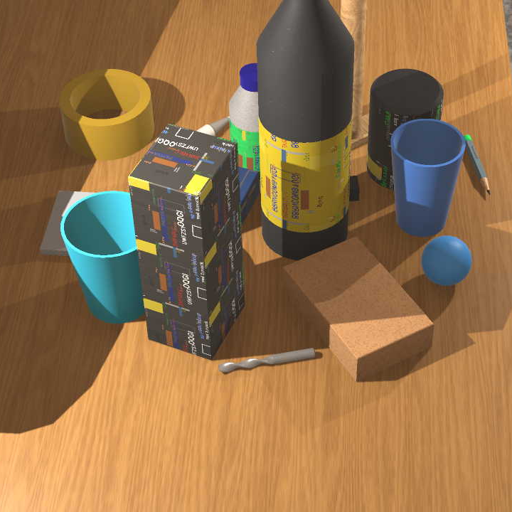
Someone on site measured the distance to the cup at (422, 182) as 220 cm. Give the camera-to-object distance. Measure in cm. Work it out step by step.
Depth = 220.0 cm (from the question)
Answer: 220.0 cm
